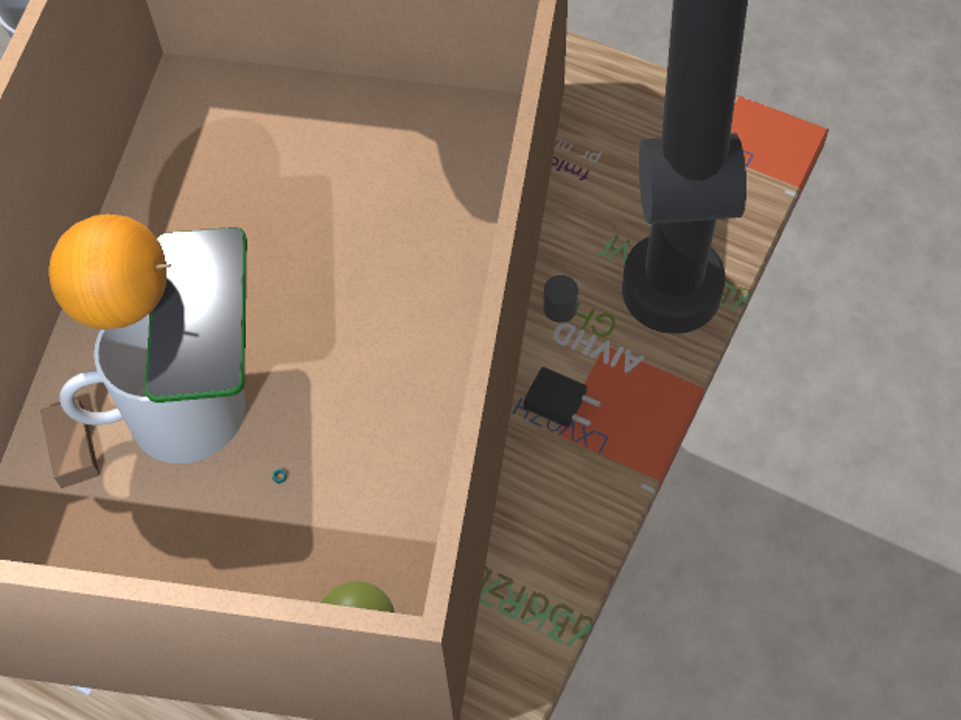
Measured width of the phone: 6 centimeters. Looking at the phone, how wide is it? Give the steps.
Actual size ~ 6.0 cm (as stated)
So the width is 6.0 cm.
